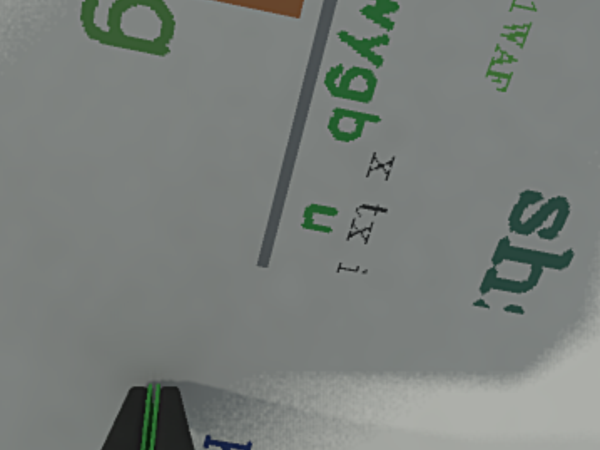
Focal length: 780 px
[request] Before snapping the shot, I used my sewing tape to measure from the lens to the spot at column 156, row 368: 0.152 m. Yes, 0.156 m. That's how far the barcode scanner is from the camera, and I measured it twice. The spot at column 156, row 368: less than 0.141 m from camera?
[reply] nope
